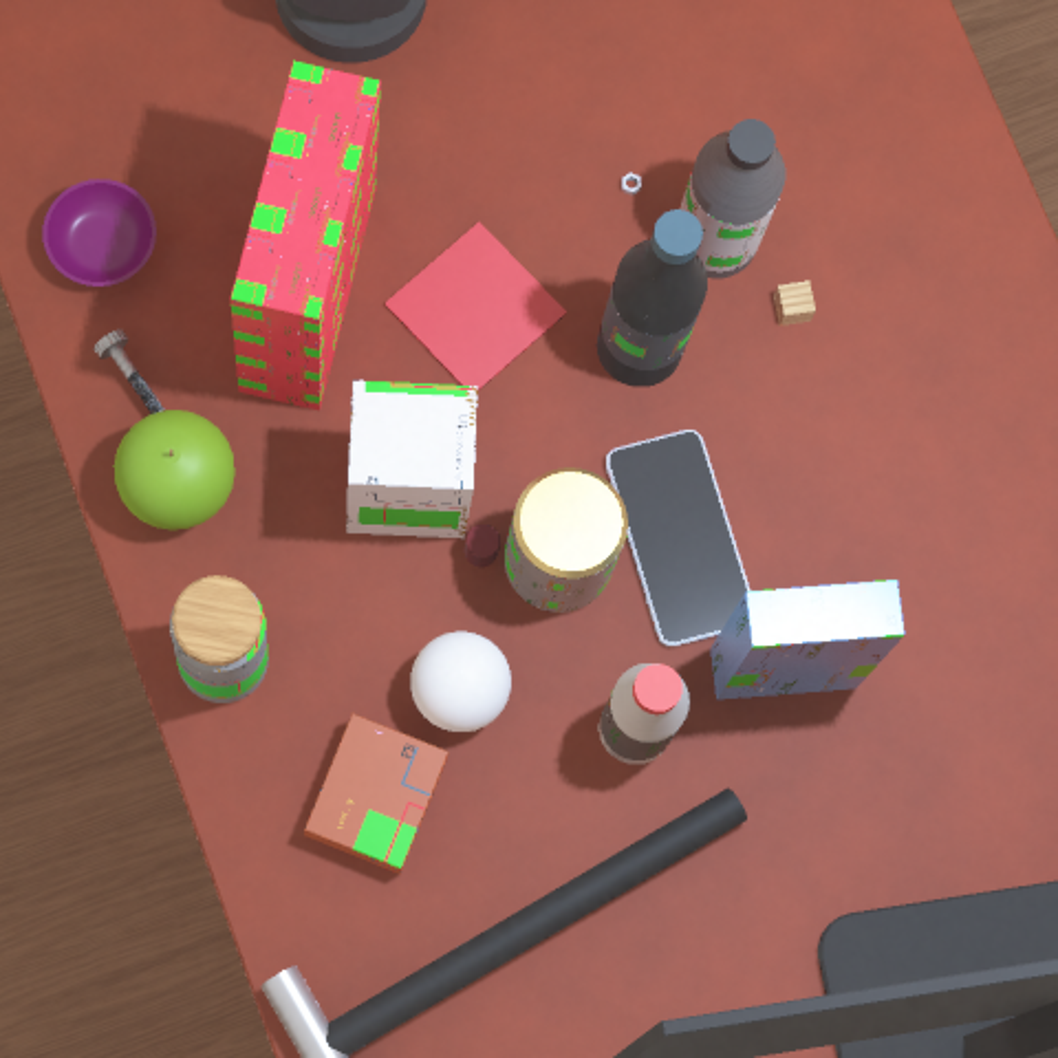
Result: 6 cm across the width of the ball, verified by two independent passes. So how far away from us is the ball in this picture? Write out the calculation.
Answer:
True span ≈ 6.0 cm (as stated)
Endpoints: (411, 682), (510, 682)
Span in pixels = 510 - 411 = 99 px
Focal length ≈ 2970 px
Depth = focal length * true span / span in pixels = 2970 * 6.0 / 99 = 180.0 cm
